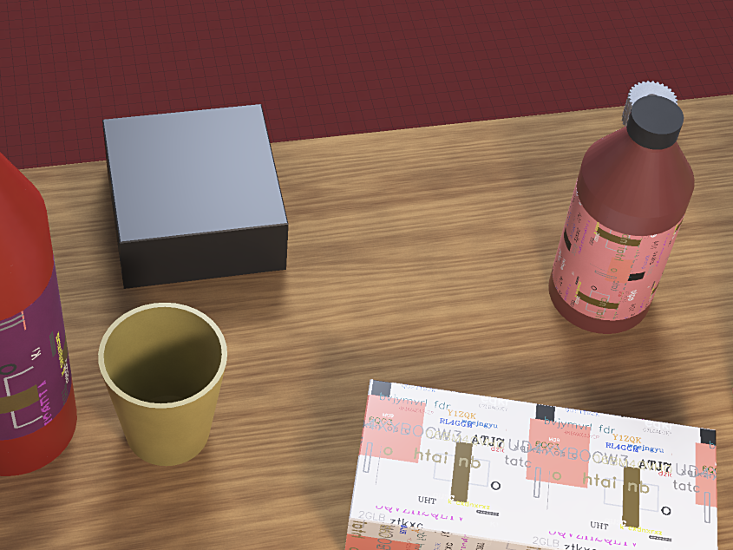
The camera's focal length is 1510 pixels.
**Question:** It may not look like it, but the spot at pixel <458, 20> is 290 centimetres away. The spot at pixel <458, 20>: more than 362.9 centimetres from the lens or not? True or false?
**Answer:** false

